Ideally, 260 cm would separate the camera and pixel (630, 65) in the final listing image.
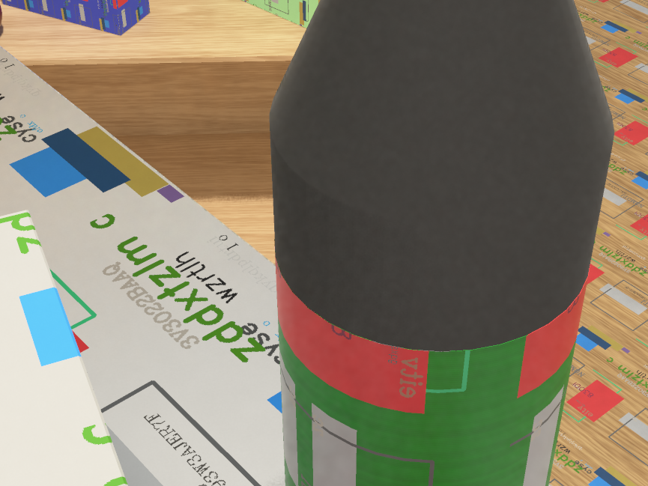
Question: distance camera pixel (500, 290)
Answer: around 24.1 cm

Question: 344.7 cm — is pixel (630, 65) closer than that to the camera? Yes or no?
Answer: yes

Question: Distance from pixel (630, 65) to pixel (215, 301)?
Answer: around 195.1 cm

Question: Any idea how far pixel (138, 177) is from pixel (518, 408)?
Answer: around 32.1 cm

